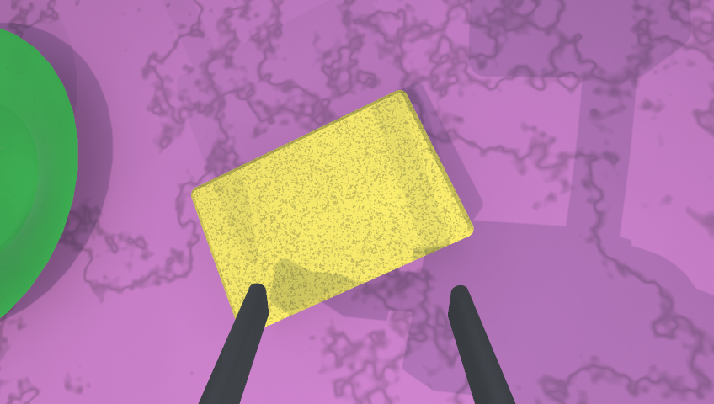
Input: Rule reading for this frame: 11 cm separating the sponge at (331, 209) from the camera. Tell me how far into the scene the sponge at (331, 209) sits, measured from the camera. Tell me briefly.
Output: In camera coordinates, the sponge at (331, 209) has a depth of 11 cm.
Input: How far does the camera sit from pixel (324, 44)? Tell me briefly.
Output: The range from the camera to pixel (324, 44) is 14.1 cm.
